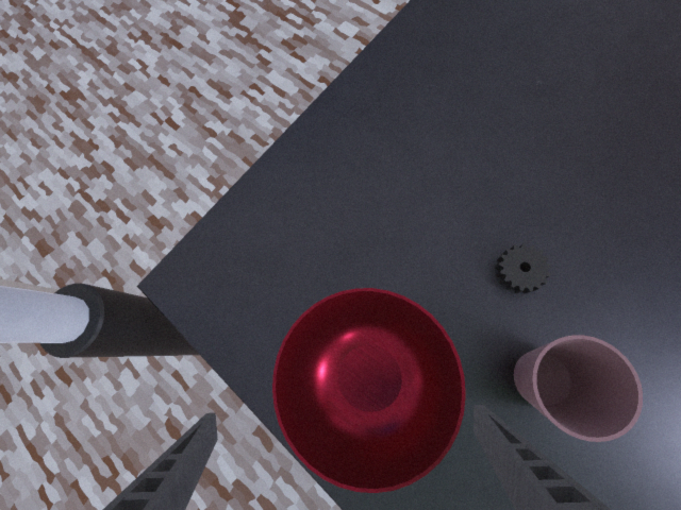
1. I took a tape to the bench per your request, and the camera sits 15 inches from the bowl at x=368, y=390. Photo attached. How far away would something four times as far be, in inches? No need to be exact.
60 inches
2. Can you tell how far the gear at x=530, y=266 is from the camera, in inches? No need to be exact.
about 15 inches
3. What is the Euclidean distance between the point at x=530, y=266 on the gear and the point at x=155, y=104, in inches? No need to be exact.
about 68 inches
